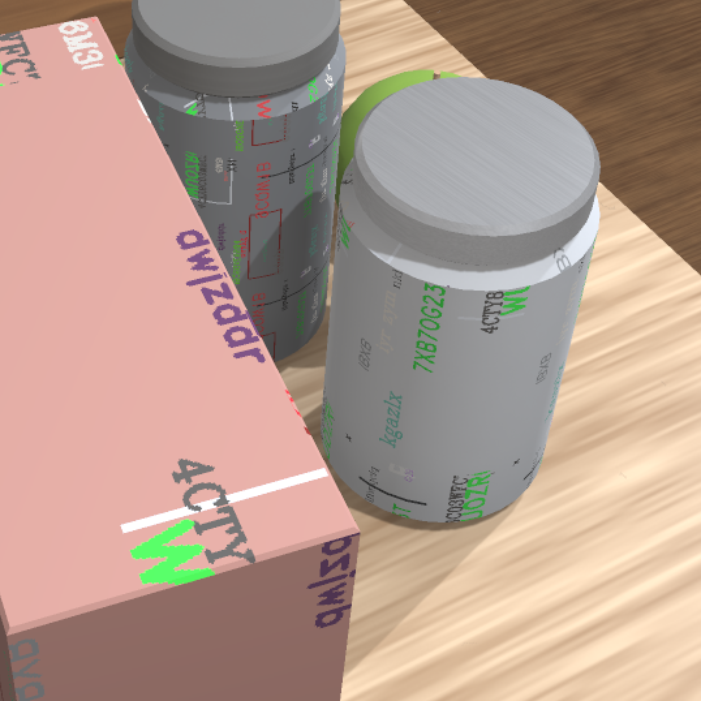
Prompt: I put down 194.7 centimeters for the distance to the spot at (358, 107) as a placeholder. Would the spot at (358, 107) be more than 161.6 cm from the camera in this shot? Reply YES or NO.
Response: NO

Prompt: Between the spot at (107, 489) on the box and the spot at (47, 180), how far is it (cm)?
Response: They're about 8.1 cm apart.

